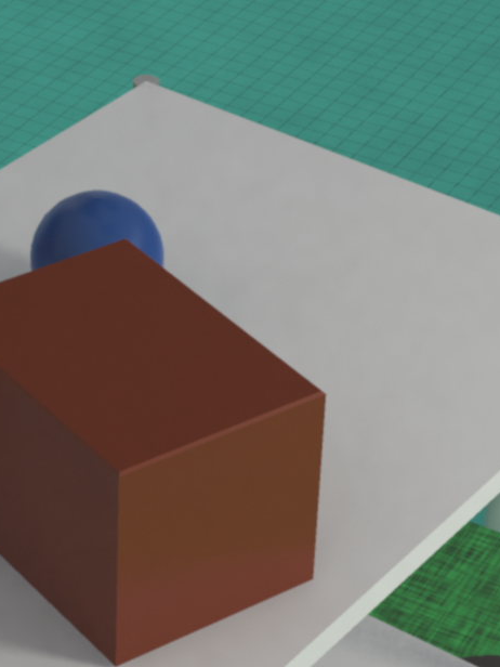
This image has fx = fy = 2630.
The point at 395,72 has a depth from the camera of 344.2cm.
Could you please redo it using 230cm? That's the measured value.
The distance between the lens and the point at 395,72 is 230cm.
